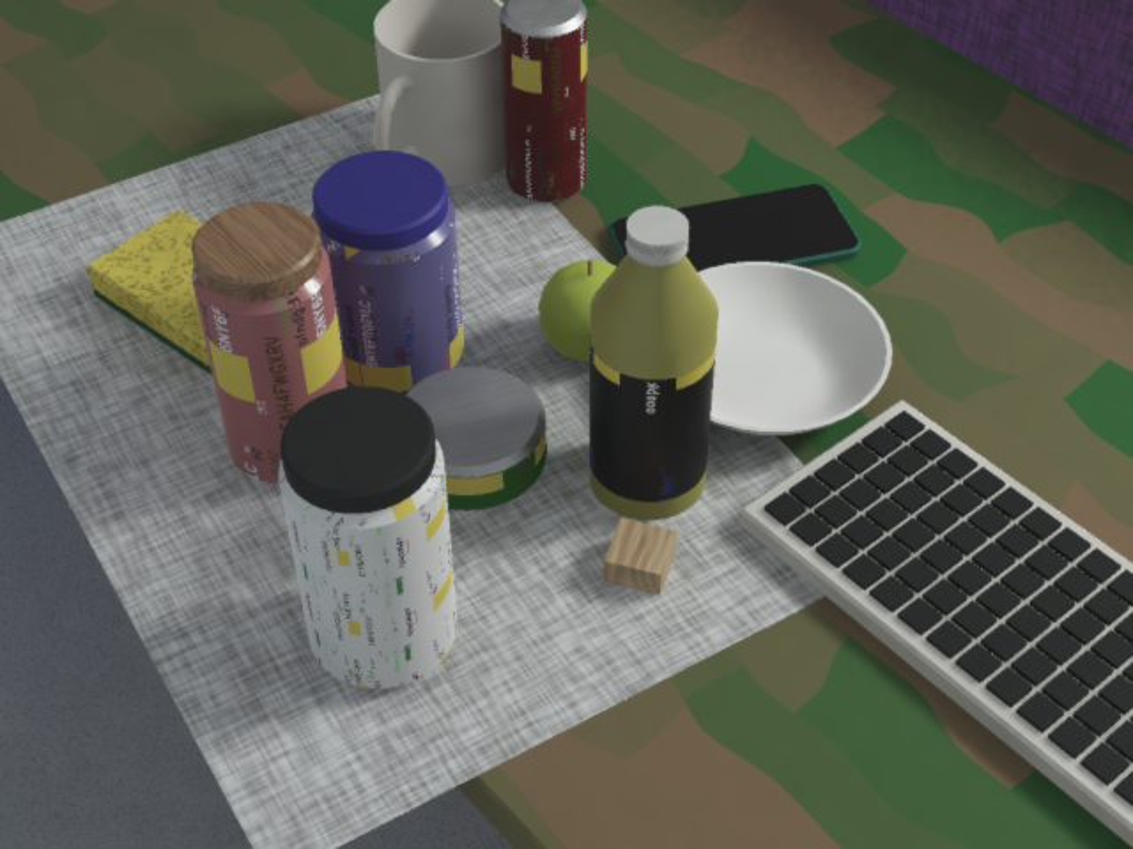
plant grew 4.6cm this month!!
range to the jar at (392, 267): 91cm
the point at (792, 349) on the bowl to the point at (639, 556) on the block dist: 20cm
